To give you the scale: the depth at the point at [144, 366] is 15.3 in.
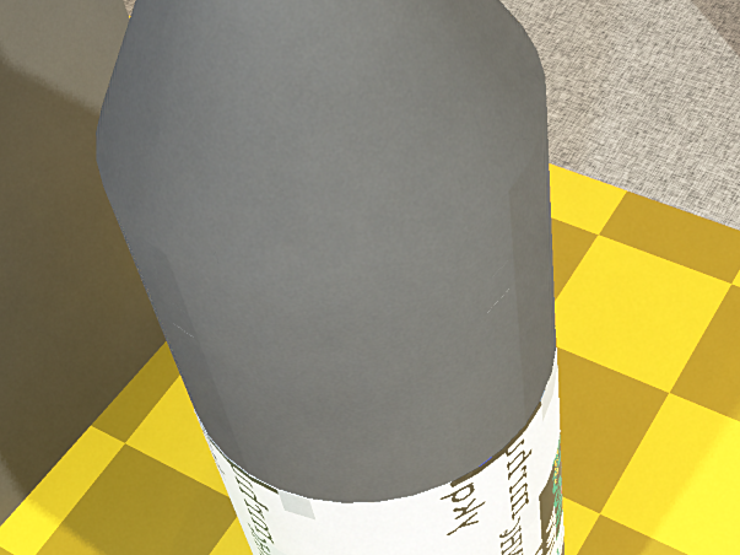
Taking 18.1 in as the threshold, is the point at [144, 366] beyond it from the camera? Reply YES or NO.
NO
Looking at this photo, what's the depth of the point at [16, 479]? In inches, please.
14.2
